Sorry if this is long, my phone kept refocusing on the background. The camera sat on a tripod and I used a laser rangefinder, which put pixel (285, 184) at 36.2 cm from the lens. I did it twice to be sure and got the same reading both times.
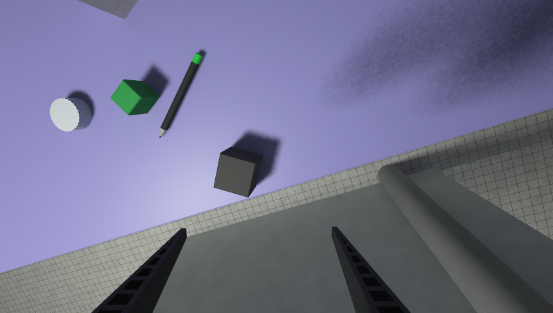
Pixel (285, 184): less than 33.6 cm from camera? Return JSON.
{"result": false}
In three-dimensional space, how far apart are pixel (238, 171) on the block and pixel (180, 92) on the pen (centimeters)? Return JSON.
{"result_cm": 13}
